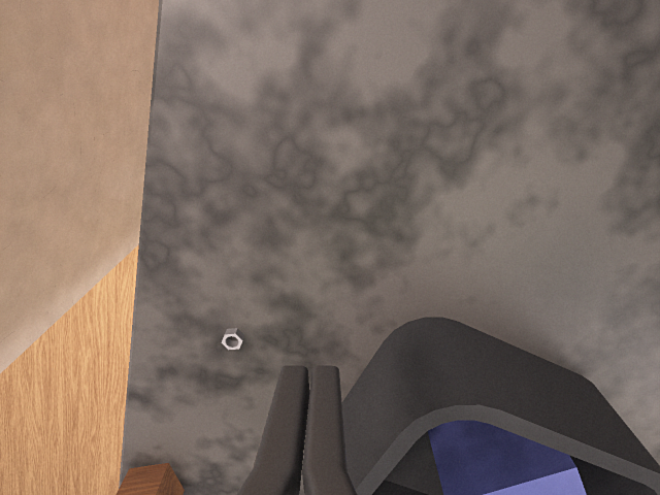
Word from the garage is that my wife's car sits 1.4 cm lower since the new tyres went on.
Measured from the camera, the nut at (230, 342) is 20.6 cm away.
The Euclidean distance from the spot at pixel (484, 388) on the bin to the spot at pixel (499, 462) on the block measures 5.4 cm.
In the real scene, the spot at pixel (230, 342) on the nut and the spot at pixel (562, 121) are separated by 18.2 cm, point to point.
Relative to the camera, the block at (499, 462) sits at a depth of 18.6 cm.
